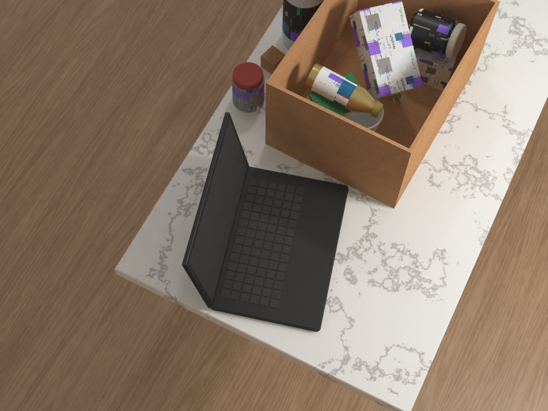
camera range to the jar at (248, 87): 6 feet
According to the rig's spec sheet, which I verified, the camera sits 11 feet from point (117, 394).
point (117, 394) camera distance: 11 feet
